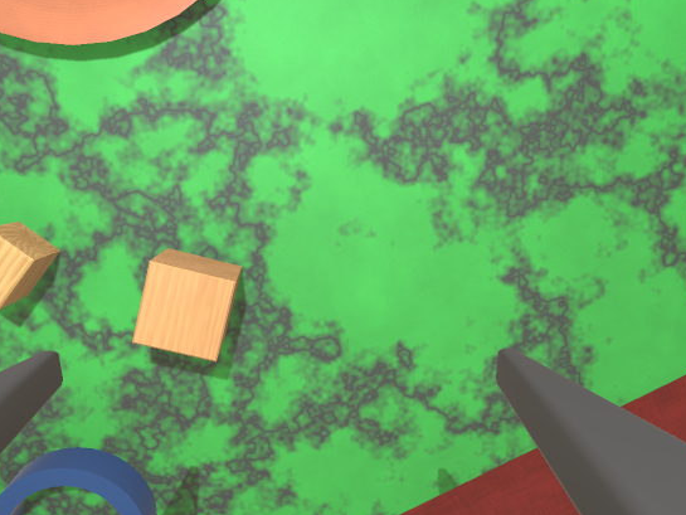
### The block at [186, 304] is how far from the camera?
270 millimetres

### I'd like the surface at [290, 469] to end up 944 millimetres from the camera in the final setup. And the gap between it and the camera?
343 millimetres

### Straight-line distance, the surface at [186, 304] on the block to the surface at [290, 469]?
147 millimetres

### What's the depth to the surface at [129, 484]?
315 millimetres

